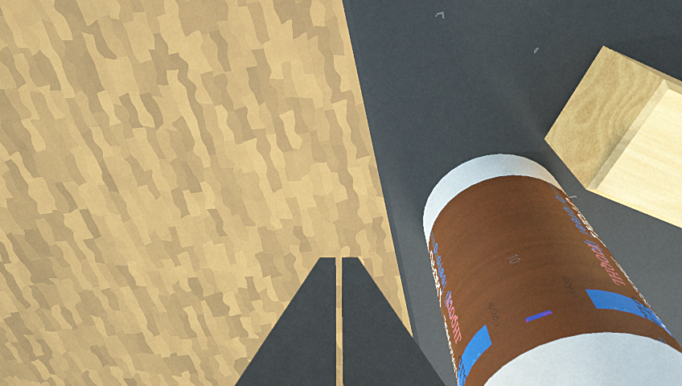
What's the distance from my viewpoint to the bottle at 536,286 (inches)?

It's 4.3 inches away.

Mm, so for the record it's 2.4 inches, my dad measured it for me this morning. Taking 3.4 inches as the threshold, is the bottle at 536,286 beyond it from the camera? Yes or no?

no

